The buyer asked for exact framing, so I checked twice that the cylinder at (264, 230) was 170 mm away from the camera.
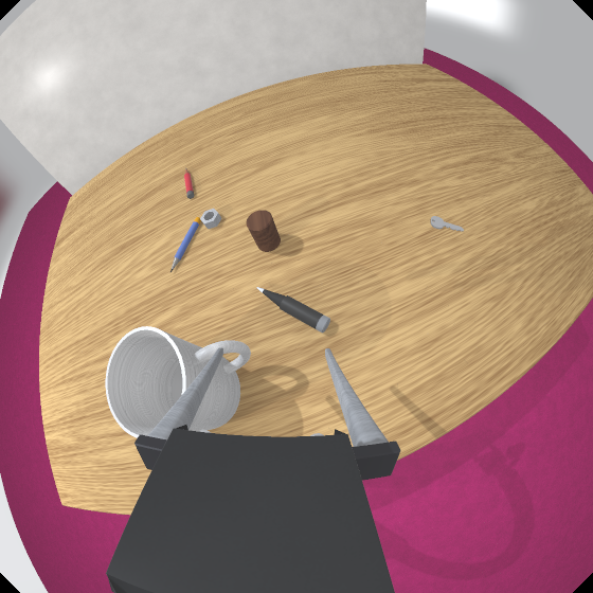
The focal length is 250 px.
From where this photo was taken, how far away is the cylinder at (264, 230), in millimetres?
170 mm
